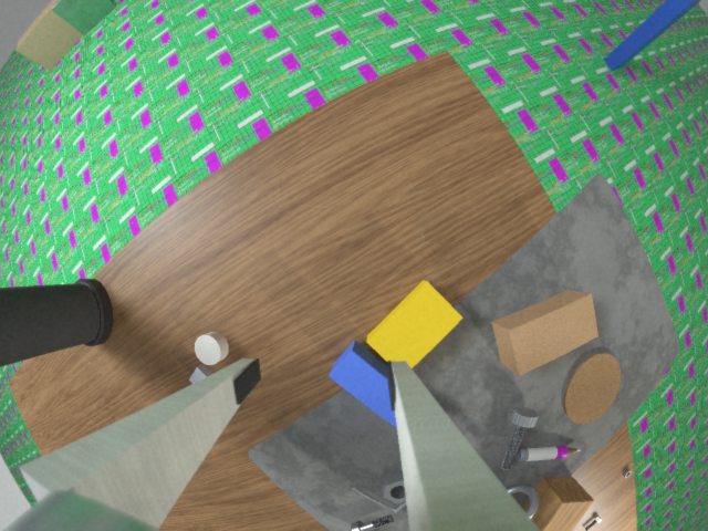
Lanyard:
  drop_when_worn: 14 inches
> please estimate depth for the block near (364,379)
9.8 inches
